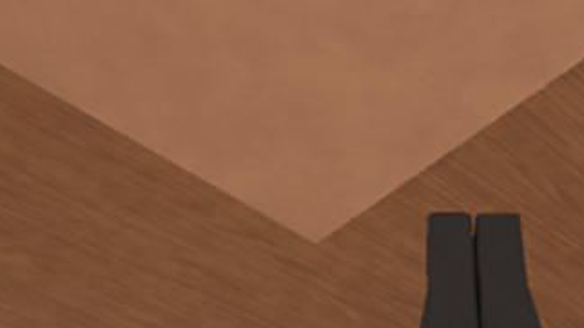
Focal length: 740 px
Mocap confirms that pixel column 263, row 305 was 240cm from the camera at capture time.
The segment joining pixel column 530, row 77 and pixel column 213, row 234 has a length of 171.2cm.
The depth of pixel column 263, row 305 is 240cm.
